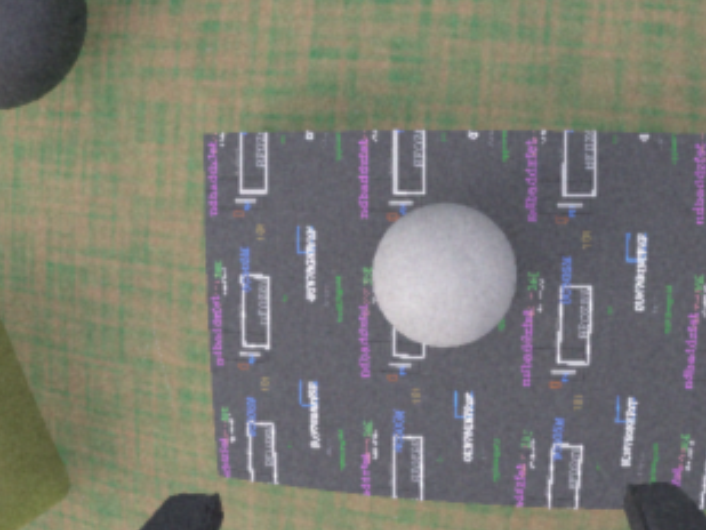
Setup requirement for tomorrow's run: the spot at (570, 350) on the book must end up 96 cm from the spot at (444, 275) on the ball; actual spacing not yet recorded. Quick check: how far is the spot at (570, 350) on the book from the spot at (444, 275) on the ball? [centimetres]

Approx. 6 cm.

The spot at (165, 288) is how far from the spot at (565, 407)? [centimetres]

Approx. 15 cm.

